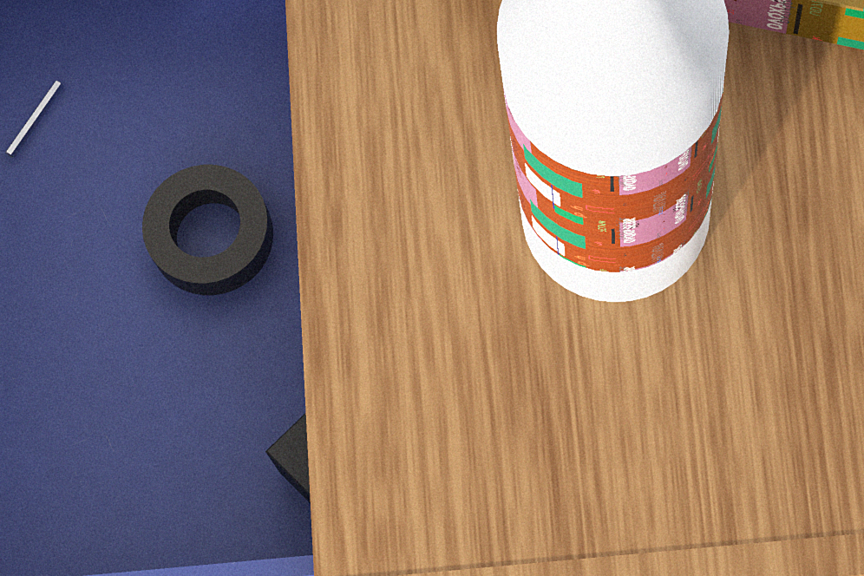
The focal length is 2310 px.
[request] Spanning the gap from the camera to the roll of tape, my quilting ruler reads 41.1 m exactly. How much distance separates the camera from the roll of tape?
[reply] Roughly 41.1 in. The 41.1 m figure must have the wrong number or unit.
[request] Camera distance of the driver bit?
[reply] 42 in
